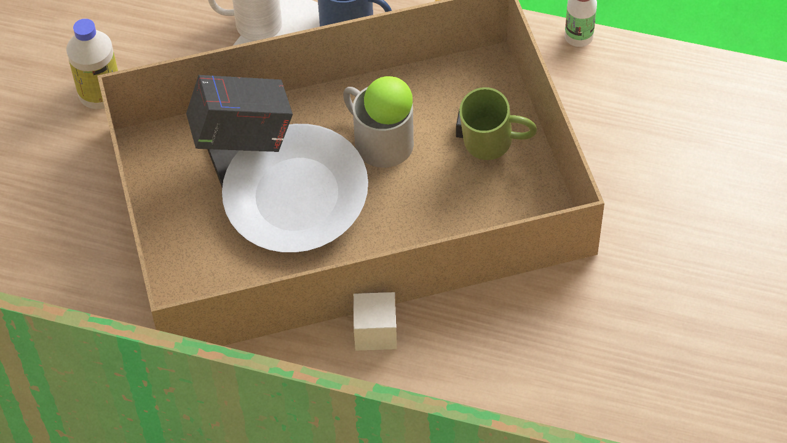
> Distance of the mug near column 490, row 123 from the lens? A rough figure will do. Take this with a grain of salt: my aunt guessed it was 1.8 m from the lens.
About 2.5 m.
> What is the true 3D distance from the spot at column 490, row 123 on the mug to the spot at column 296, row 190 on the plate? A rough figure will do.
About 0.3 m.
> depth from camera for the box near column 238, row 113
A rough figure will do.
About 2.4 m.
